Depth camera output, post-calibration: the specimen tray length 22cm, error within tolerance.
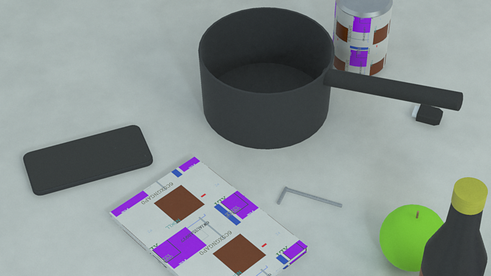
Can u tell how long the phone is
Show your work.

Depth ≈ 121.0 cm
Edges: (28, 175), (146, 143)
Size in pixels = sqrt((146 - 28)^2 + (175 - 143)^2) = 122 px
Focal length ≈ 980 px
Real size = depth * size in pixels / focal length = 121.0 * 122 / 980 = 15.1 cm
